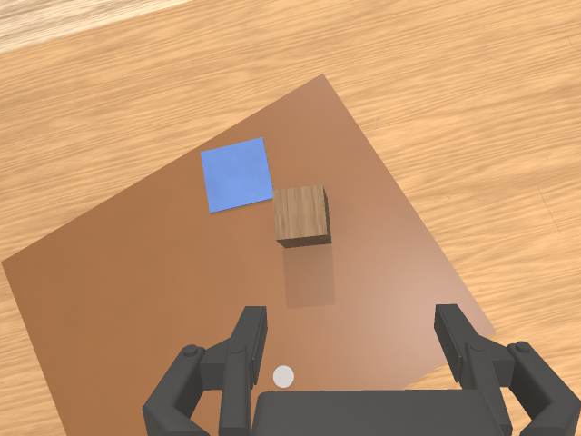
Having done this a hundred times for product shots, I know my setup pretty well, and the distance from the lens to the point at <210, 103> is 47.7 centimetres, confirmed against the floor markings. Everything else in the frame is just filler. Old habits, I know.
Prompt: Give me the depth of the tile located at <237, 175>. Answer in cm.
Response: 44.7

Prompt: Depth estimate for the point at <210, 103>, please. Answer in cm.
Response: 47.7

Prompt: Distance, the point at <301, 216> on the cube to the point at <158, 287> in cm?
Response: 16.4

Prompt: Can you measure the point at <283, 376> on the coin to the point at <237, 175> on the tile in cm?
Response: 19.7

